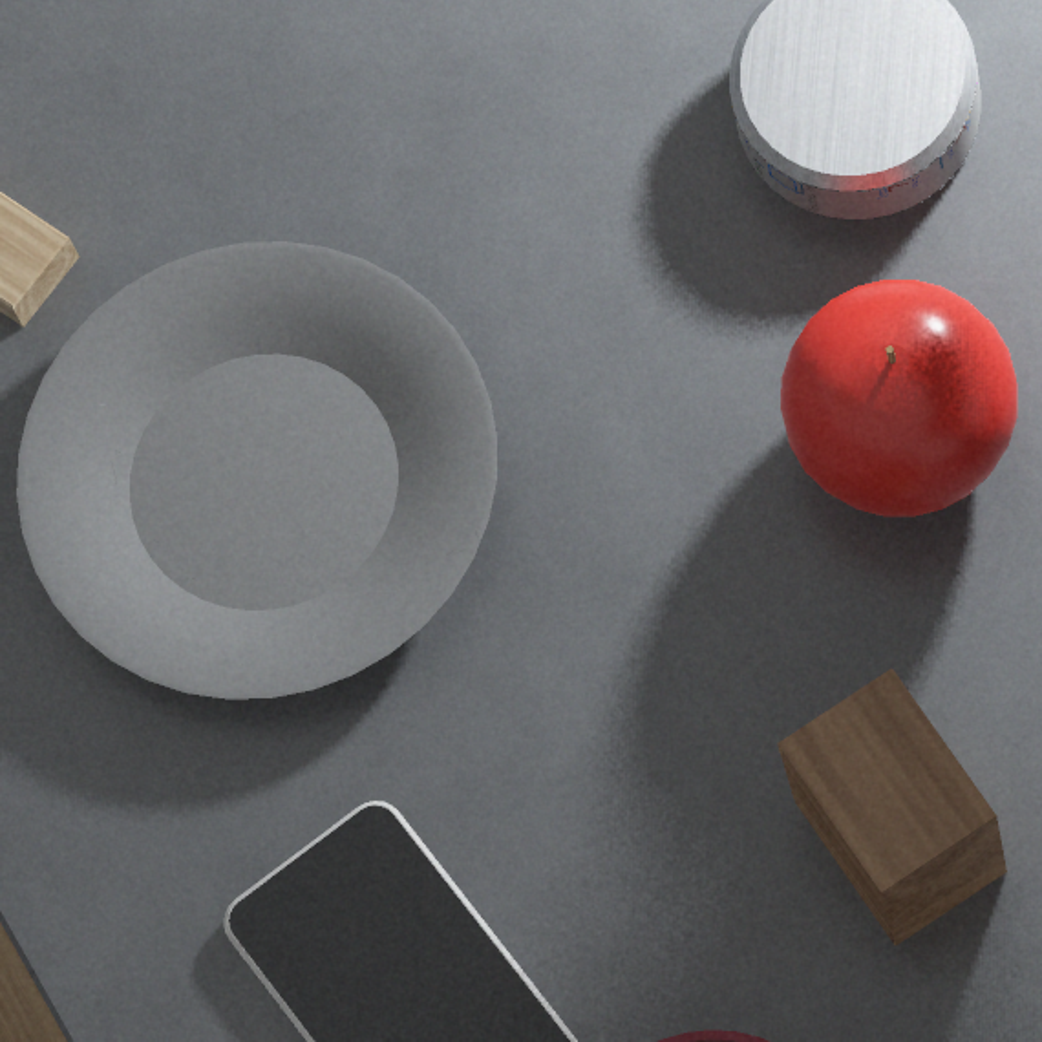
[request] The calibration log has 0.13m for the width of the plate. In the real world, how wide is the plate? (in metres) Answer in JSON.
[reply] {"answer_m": 0.13}
